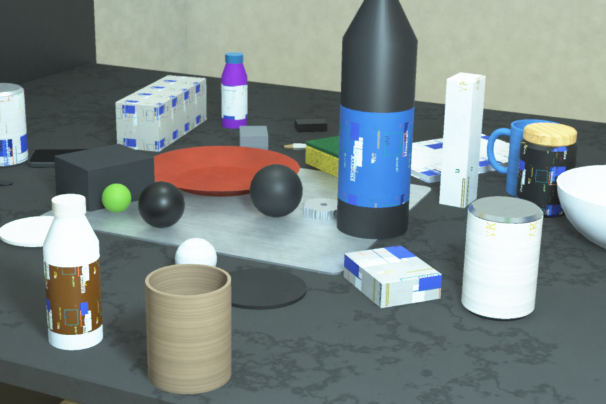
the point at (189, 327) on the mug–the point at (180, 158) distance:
66.5 cm
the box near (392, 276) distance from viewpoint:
110.8 cm
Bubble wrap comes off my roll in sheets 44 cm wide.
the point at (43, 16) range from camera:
209.6 cm
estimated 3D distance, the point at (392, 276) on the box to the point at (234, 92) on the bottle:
72.8 cm
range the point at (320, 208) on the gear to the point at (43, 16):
98.4 cm
